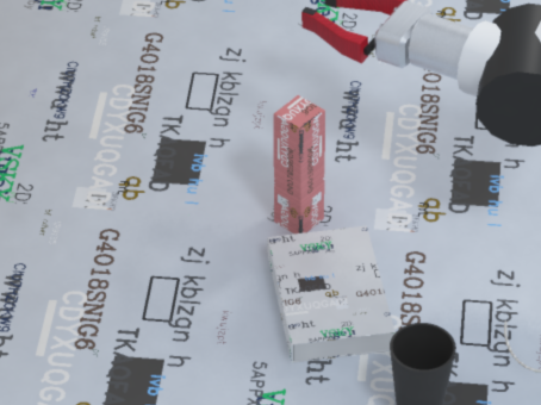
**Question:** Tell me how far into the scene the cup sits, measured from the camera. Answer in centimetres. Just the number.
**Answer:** 255

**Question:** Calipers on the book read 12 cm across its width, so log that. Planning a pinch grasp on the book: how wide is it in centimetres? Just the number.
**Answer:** 12

